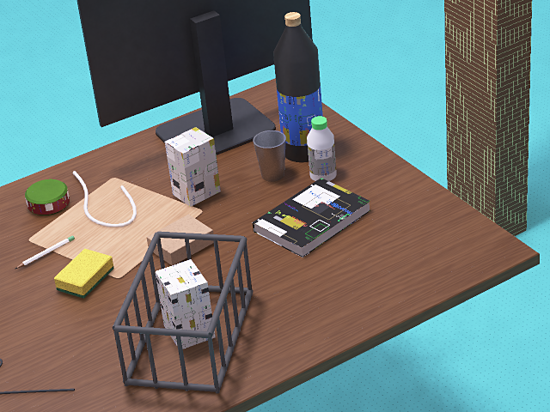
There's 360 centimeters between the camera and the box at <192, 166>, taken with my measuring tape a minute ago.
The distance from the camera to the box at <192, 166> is 360 centimeters.
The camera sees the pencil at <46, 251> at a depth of 353 centimeters.
